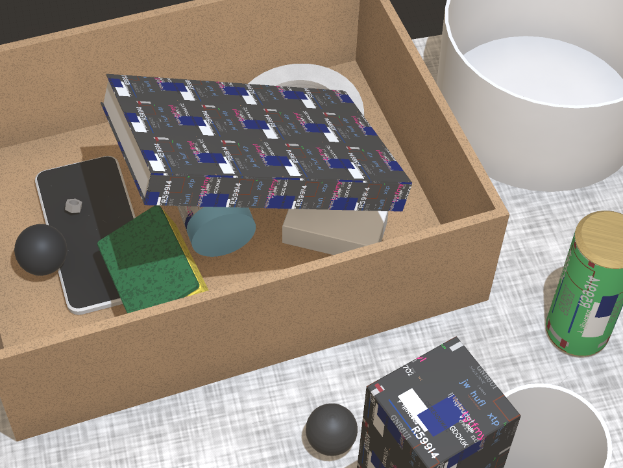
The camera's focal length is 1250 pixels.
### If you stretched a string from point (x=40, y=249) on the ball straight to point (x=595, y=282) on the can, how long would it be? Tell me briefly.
Somewhere around 44 cm.

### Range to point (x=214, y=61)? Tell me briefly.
Close to 114.2 cm.

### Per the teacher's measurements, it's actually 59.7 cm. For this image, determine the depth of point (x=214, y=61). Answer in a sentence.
The answer is 59.7 cm.

